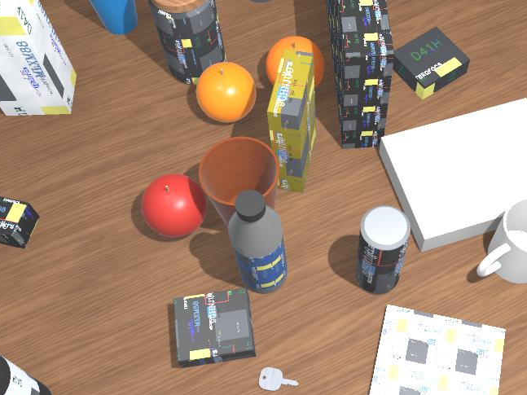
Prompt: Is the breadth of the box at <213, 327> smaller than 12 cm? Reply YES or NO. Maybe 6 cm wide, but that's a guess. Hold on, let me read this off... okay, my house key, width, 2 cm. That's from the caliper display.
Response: YES

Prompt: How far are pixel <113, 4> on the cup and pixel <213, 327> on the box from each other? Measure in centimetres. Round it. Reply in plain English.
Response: It's about 48 cm.

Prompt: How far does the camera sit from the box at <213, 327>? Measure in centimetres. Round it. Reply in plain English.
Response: 79 cm from the camera.

